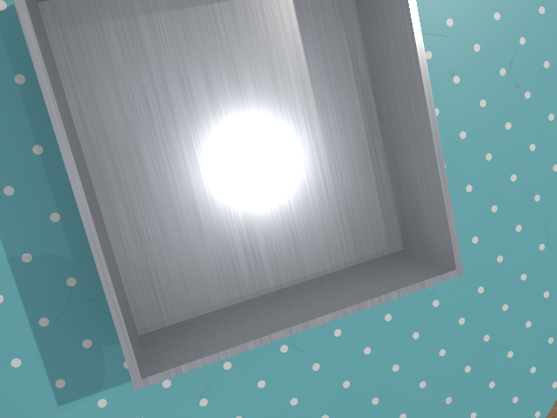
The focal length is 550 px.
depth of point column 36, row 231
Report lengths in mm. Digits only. 212
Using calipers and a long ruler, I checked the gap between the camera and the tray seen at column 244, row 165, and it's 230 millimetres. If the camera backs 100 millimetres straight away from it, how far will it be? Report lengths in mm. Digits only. 330
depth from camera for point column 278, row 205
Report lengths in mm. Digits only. 236
